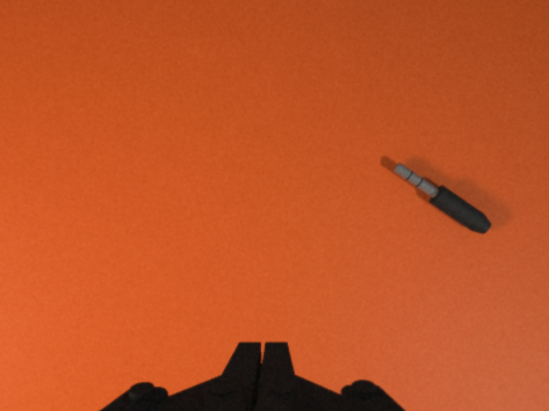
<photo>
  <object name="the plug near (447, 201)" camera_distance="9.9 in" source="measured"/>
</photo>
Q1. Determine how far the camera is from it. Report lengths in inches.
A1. 9.9 in

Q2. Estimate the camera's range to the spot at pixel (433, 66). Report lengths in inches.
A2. 10.5 in

